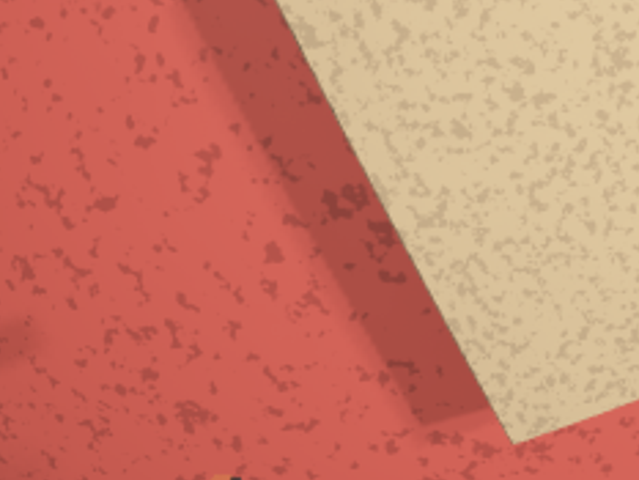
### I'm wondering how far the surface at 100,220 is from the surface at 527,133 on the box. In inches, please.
roughly 5.1in

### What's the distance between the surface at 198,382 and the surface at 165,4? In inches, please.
roughly 4.7in

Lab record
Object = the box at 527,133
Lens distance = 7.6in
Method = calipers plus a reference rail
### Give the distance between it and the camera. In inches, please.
7.6in

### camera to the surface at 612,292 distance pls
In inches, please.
roughly 8.1in

